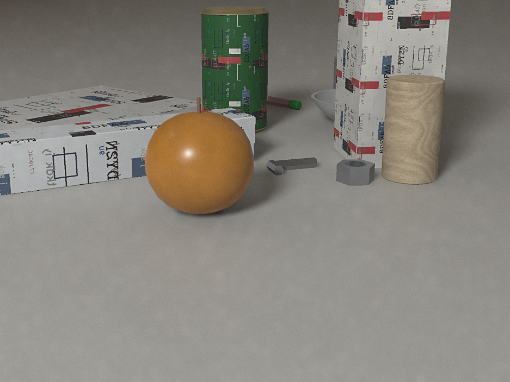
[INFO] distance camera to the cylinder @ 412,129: 52.2 centimeters
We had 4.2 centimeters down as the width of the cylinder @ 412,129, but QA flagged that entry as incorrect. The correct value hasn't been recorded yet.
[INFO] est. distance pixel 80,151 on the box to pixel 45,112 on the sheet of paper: 30.2 centimeters
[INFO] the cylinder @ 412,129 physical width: 4.1 centimeters
